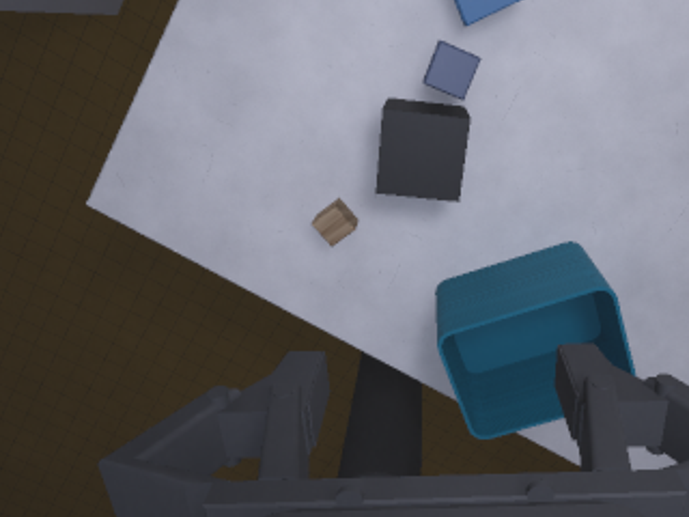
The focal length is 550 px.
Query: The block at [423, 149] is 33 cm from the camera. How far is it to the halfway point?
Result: 16.5 cm
